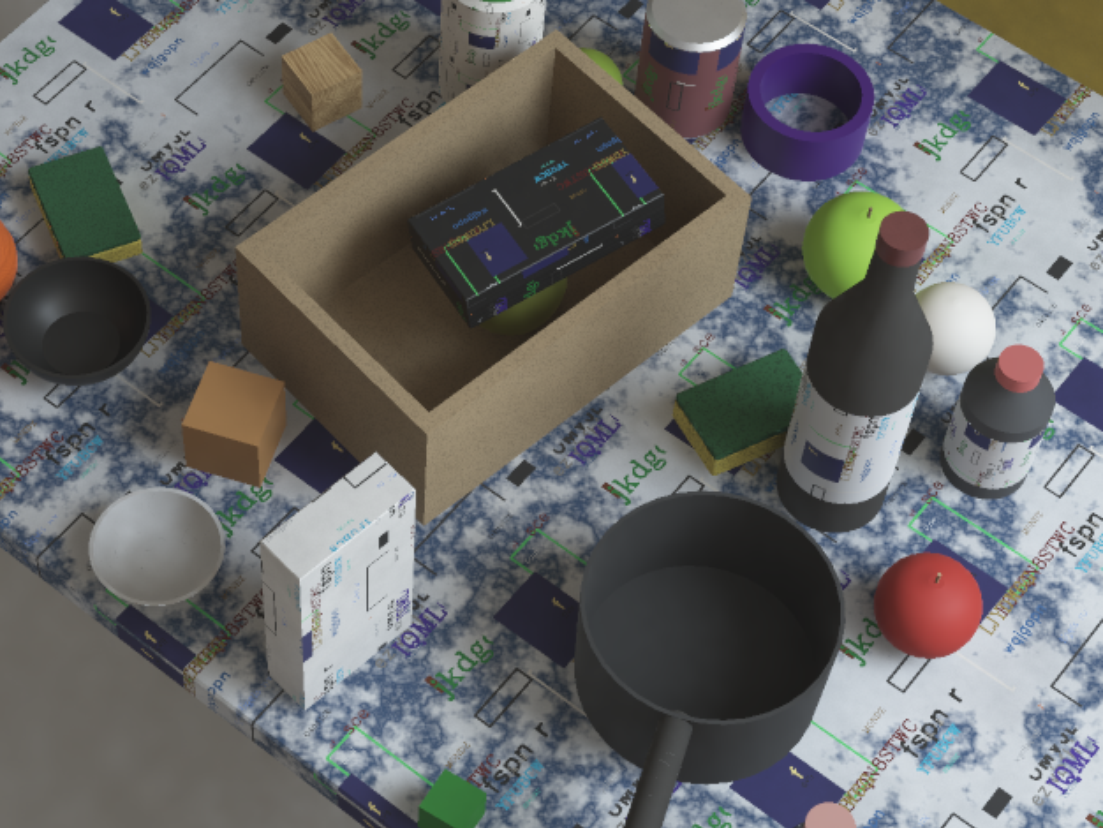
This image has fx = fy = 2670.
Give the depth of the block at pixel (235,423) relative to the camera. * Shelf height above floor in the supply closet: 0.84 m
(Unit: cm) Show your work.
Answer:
Physical size ≈ 6.9 cm
Endpoints: (189, 410), (281, 437)
Size in pixels = √((281 − 189)² + (437 − 410)²) = 96 px
Depth = focal length × physical size / size in pixels = 2670 × 6.9 / 96 = 191.9 cm
